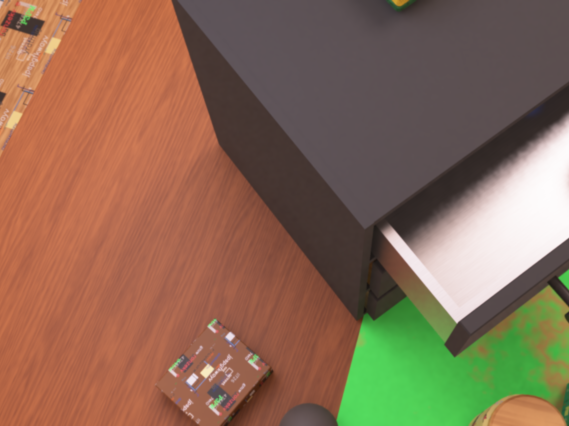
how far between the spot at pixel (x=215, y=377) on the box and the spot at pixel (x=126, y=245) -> Approximately 17.7 cm.
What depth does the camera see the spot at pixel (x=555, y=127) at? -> Approximately 65.6 cm.
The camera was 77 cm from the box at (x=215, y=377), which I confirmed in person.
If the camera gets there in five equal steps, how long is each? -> 15.4 cm.
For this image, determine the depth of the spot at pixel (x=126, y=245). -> Approximately 85.3 cm.
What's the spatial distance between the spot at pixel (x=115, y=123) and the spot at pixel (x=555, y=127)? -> Approximately 47.4 cm.
